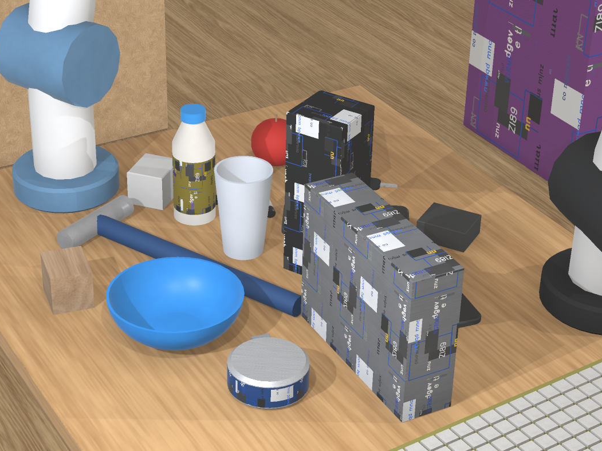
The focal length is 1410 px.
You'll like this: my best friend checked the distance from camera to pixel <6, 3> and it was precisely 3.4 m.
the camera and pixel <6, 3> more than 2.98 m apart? Yes
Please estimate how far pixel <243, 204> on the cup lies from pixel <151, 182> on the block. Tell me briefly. The distance from pixel <243, 204> on the cup to pixel <151, 182> on the block is 0.18 m.
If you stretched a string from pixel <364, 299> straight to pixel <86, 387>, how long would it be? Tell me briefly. Taking depth into account, pixel <364, 299> and pixel <86, 387> are 0.31 m apart.
